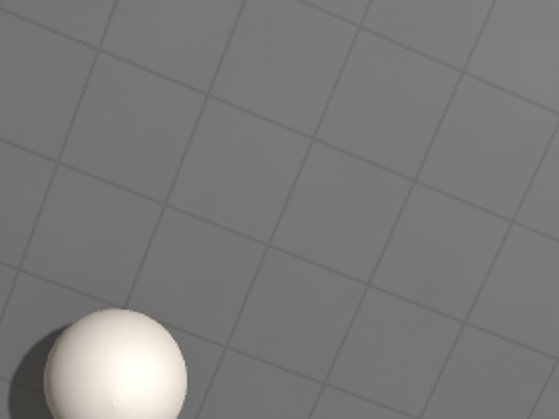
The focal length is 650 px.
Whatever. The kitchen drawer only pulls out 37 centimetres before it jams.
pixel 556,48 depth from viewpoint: 31.7 centimetres
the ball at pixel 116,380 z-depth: 21.8 centimetres
